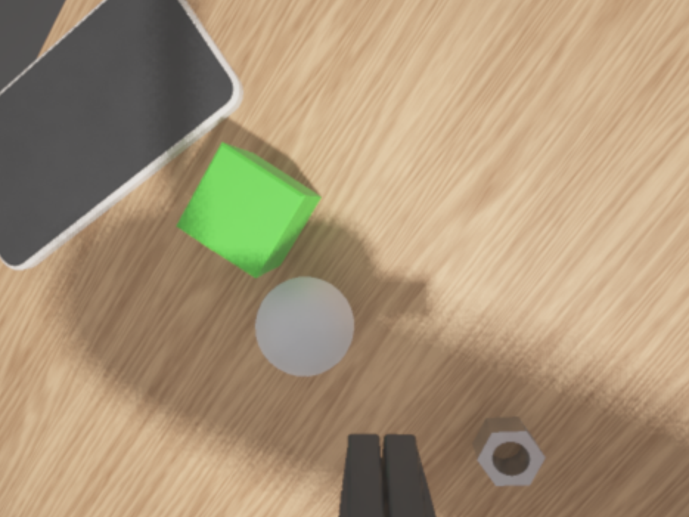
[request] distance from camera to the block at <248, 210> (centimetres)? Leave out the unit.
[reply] 16.6
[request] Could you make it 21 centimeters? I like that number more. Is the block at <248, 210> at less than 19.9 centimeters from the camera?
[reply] yep
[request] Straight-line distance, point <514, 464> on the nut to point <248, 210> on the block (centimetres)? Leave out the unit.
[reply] 16.8
